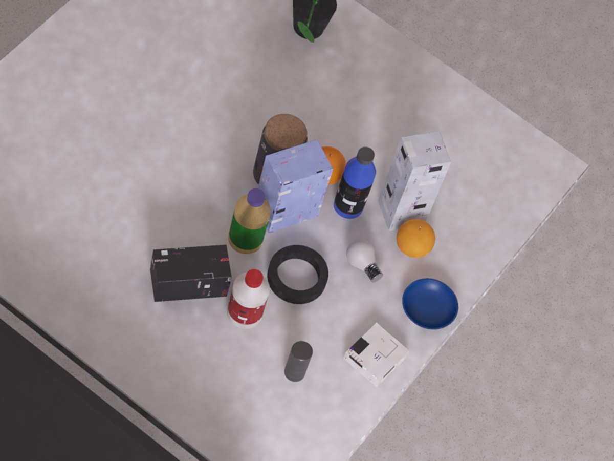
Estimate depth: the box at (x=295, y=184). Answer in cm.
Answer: 296
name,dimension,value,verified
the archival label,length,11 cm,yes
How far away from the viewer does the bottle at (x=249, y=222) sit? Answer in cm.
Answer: 296
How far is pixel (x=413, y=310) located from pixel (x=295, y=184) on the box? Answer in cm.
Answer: 32
